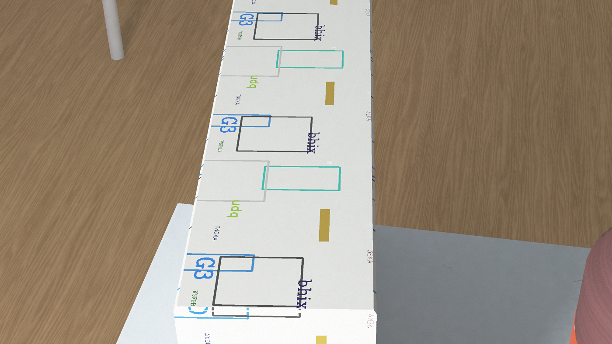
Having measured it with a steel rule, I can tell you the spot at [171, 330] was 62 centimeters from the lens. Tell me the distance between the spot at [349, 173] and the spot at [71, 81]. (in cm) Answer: Approx. 247.8 centimeters
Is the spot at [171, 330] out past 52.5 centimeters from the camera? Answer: Yes
